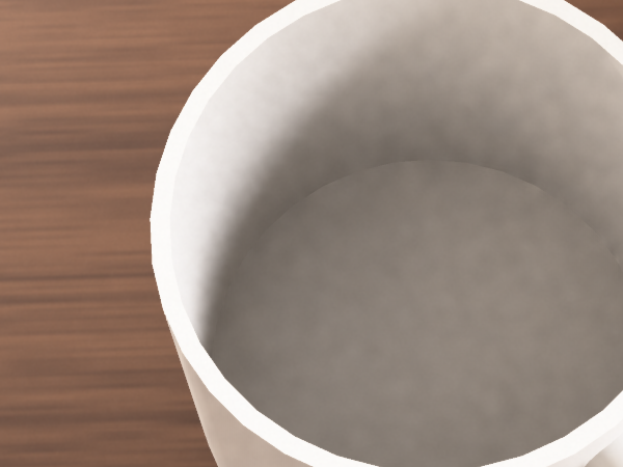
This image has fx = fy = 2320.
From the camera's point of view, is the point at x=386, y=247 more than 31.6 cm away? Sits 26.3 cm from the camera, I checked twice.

no

